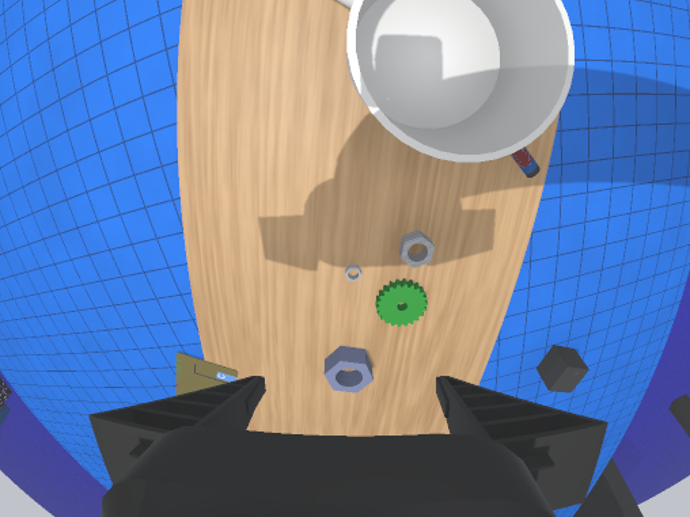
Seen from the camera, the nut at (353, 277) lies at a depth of 0.24m.
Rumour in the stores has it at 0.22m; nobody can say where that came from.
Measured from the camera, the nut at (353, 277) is 0.24m away.
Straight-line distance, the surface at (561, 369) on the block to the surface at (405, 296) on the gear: 0.15m.
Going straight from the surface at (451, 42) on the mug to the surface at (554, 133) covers 0.09m.
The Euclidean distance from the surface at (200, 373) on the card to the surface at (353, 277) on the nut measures 0.16m.
